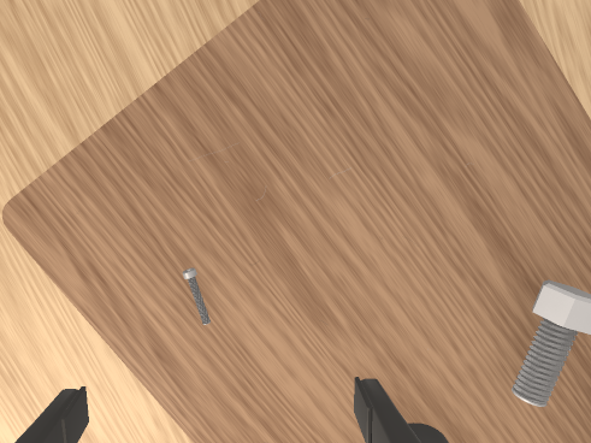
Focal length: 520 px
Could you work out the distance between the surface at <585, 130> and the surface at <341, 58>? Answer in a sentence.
I'd say 5.6 inches.
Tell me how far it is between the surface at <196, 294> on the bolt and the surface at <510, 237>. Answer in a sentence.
My estimate is 7.2 inches.
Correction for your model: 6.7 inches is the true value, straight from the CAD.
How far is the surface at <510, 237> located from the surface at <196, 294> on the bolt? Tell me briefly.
Straight line: 6.7 inches.
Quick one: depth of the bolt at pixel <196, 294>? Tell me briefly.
10.8 inches.
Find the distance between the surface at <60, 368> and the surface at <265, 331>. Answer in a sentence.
I get 4.6 inches.
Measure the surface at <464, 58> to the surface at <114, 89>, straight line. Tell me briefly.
Straight line: 6.9 inches.
